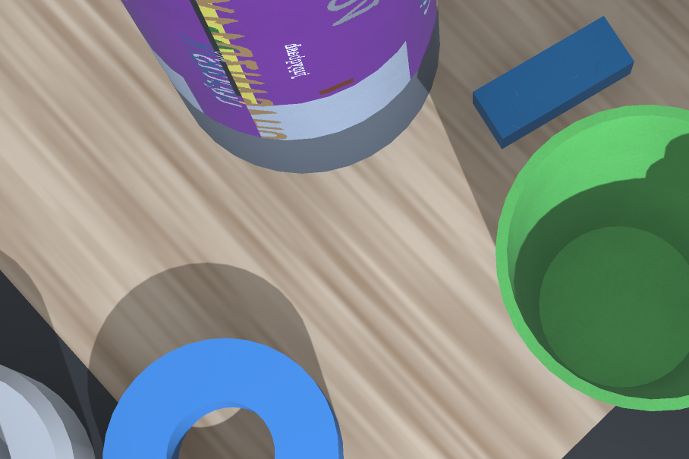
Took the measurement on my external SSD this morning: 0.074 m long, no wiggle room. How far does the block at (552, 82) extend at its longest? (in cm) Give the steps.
Distance ≈ 48.1 cm
Edge pixels: (484, 122), (620, 42)
Size in the image = √((620 − 484)² + (122 − 42)²) = 158 px
Focal length ≈ 1510 px
Real size = distance × size in the image ÷ focal length = 48.1 × 158 ÷ 1510 = 5.0 cm
